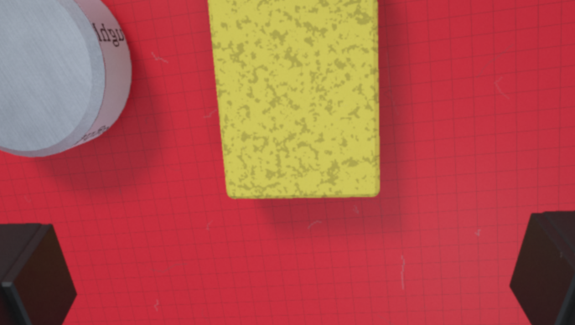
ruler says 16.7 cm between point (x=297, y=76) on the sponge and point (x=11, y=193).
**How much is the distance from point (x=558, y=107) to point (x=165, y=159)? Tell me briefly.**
17.4 cm

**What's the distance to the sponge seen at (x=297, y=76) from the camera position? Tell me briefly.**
Depth: 17.5 cm.

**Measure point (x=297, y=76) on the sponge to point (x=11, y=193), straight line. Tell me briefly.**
16.7 cm

